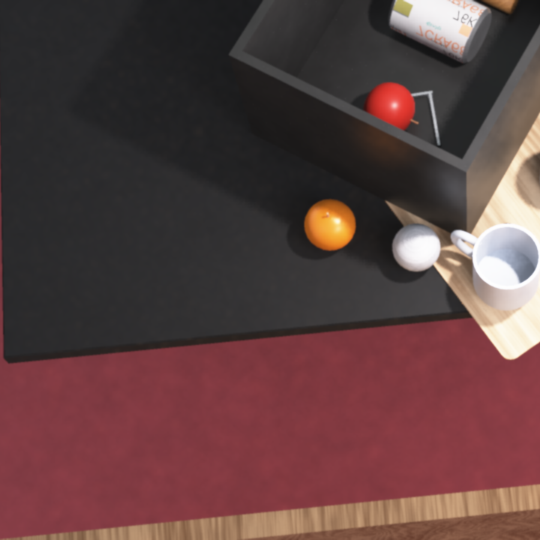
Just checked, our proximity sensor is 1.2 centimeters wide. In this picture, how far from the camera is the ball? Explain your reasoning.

Real span ≈ 5.6 cm
Opposite edges: (392, 247), (439, 247)
Span in the image = 439 − 392 = 47 px
Focal length ≈ 1720 px
Depth = focal length × real span / span in the image = 1720 × 5.6 / 47 = 204.9 cm
